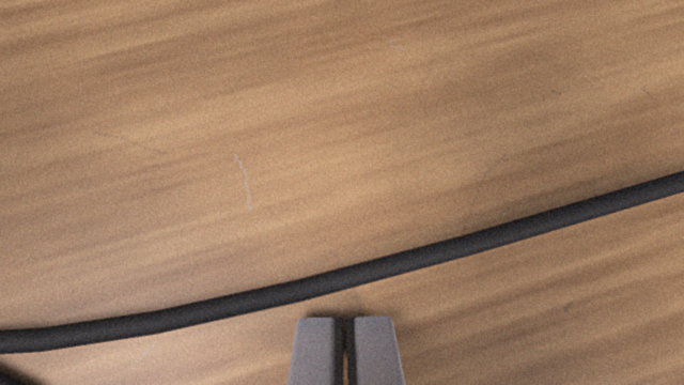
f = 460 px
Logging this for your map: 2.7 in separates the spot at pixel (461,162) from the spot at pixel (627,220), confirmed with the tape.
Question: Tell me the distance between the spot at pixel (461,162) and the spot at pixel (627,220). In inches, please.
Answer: I get 2.7 in.

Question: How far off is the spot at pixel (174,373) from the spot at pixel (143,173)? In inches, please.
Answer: Straight line: 2.8 in.

